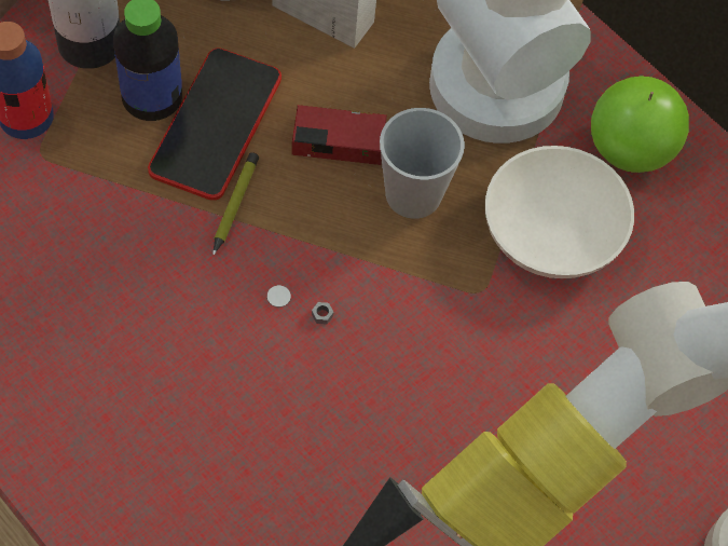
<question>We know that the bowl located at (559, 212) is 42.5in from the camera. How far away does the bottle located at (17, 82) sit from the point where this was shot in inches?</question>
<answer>Around 40.5in</answer>
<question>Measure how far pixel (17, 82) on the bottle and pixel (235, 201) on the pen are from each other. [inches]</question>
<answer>Around 6.5in</answer>
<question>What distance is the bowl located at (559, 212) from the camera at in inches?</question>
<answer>42.5in</answer>
